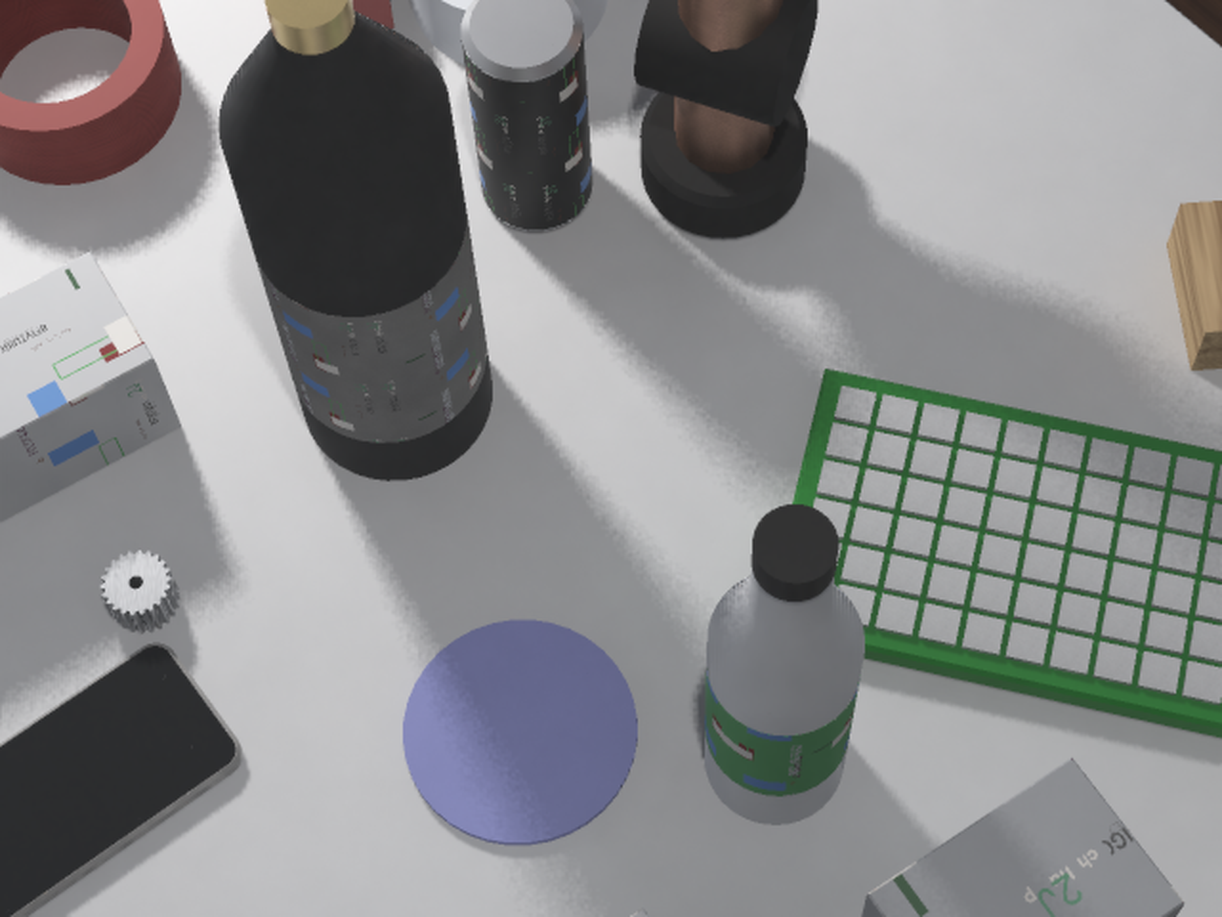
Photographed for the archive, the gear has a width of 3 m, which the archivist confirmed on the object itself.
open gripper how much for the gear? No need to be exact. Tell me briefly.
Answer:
It looks closer to 3cm, so I'd double-check that 3 m.
